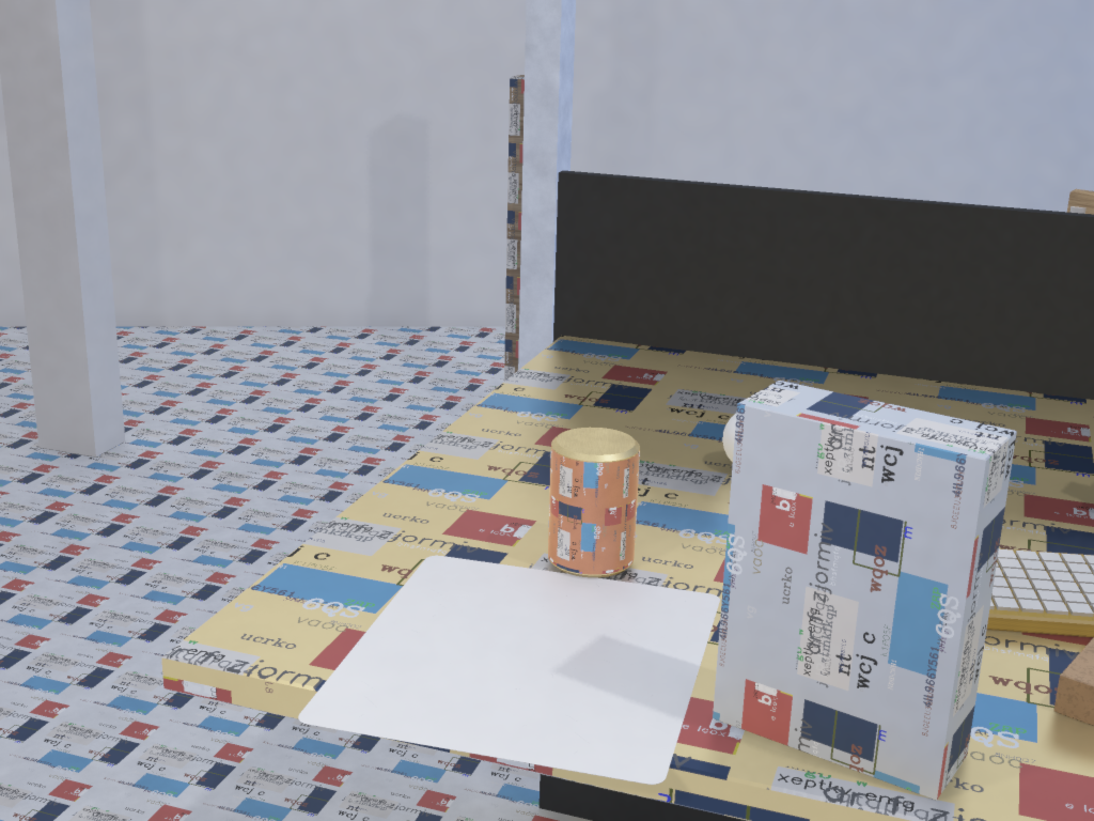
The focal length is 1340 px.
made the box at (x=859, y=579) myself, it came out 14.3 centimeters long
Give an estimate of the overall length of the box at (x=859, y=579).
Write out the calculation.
True size = 14.3 cm (from the question)
So the length is 14.3 cm.
